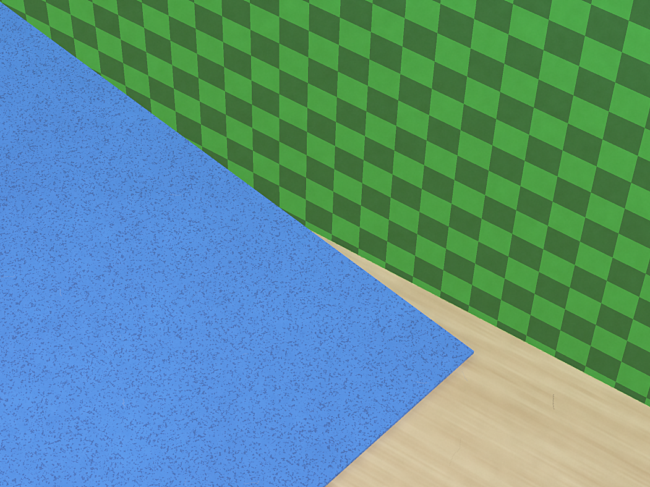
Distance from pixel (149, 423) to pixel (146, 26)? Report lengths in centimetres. 76.9
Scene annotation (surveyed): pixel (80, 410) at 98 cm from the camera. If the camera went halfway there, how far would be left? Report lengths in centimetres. 49
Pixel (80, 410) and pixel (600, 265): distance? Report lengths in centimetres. 66.4
